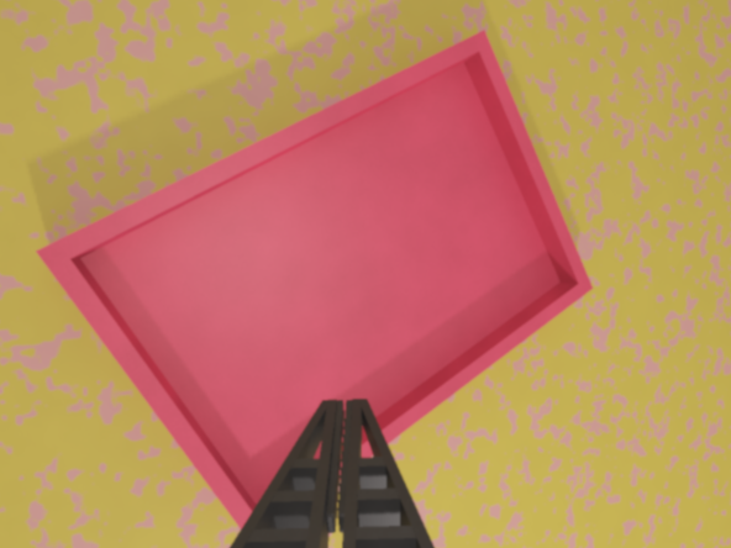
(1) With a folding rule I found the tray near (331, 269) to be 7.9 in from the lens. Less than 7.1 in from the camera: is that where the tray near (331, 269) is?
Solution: Nope
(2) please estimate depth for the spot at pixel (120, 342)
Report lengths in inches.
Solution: 6.4
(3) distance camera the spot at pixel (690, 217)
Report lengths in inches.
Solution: 10.8
